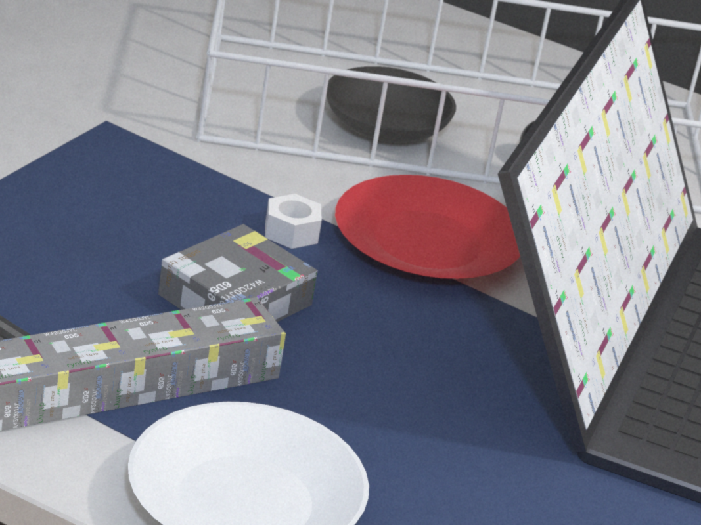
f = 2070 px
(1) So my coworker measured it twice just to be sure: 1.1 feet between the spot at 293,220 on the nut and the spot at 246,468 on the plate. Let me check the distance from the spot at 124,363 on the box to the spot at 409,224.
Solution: ~1.3 feet
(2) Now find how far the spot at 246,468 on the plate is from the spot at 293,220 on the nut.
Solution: 1.1 feet
